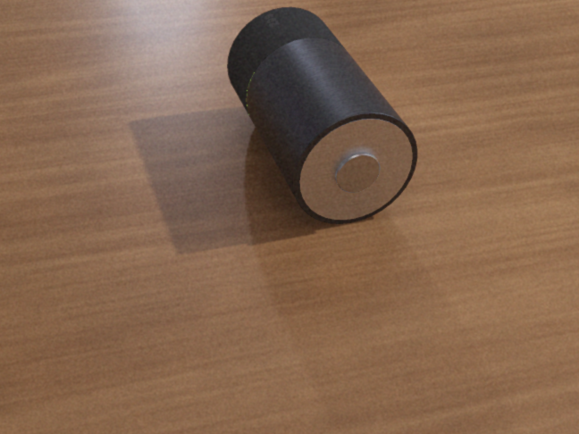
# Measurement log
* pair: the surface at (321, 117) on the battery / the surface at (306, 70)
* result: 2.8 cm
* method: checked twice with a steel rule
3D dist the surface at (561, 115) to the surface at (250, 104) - 13.2 cm.
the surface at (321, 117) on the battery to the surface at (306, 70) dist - 2.8 cm.
